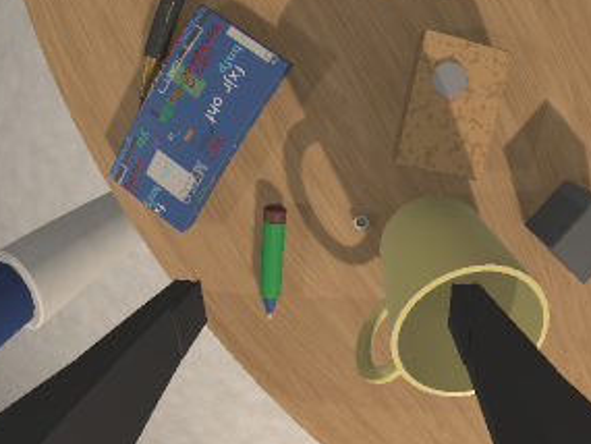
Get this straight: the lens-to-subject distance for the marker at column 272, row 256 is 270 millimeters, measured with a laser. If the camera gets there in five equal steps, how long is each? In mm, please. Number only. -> 54
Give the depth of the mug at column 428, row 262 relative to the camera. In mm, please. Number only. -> 172
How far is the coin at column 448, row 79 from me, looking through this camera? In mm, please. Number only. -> 197
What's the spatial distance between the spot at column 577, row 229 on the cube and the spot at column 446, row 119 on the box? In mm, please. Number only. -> 112
